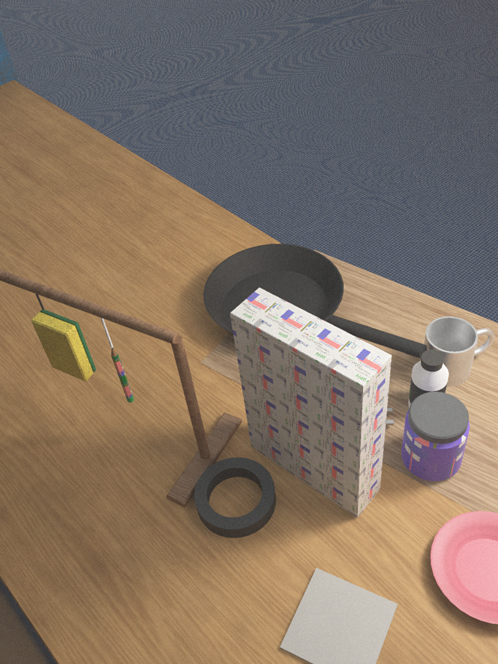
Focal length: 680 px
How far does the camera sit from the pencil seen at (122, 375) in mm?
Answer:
941
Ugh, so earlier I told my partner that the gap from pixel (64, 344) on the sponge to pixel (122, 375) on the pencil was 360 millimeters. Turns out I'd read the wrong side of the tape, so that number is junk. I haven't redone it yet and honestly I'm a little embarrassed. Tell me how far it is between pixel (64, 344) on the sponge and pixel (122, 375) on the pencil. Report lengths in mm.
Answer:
88
